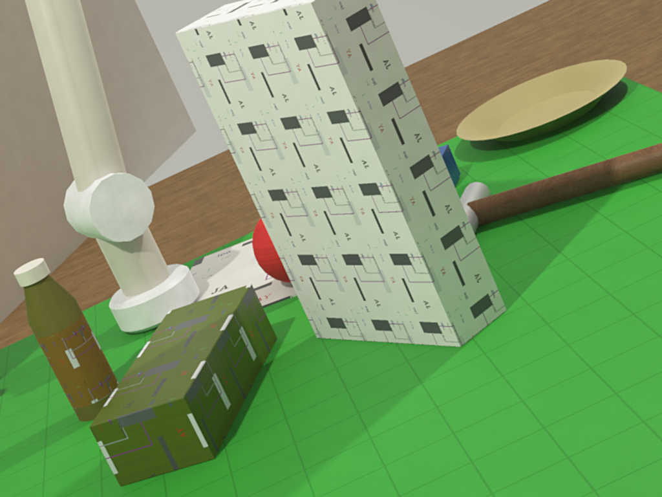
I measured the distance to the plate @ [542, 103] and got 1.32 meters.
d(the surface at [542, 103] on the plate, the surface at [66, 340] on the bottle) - 0.48 meters
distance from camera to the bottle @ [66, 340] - 1.06 meters
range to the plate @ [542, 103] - 1.32 meters
